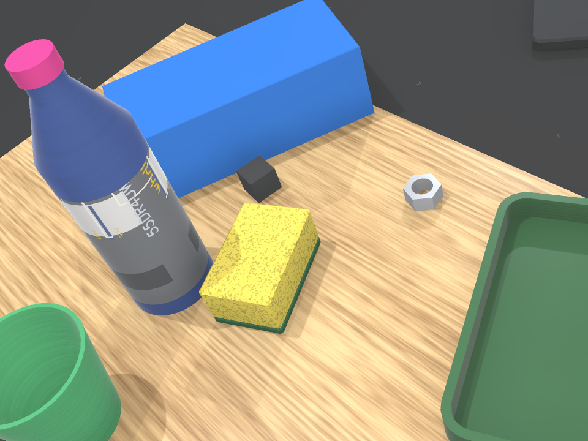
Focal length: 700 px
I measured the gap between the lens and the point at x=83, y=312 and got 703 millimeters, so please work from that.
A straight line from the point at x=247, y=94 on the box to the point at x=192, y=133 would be 70 millimeters long.
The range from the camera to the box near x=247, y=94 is 716 millimeters.
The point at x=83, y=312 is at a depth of 703 millimeters.
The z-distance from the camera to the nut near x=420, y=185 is 688 millimeters.
